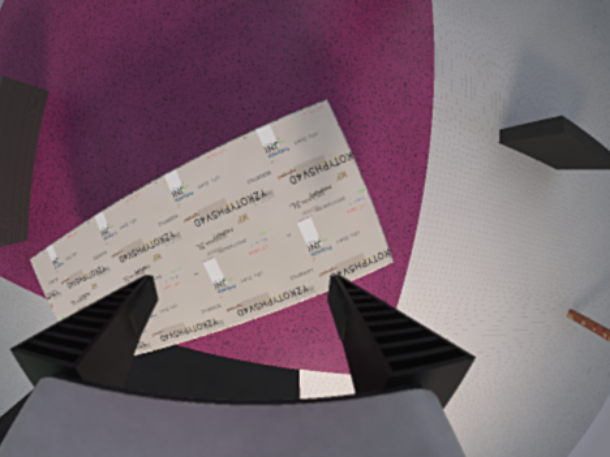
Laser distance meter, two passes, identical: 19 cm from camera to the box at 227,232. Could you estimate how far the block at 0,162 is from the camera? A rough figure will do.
20 cm
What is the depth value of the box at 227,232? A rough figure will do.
19 cm
